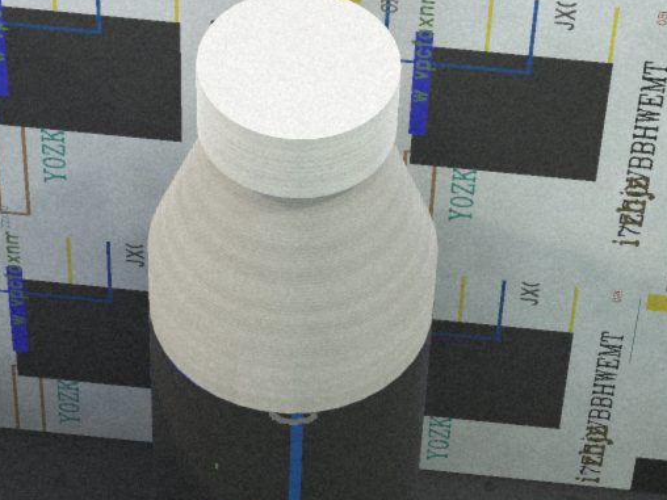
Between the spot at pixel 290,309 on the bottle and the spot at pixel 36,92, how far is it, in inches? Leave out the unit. 2.6
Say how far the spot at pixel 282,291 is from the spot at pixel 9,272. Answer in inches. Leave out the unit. 3.6
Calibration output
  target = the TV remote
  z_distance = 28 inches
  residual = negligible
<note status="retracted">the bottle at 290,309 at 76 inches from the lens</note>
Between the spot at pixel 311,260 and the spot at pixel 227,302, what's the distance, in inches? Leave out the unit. 0.6
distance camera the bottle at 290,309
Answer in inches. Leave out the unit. 18.2
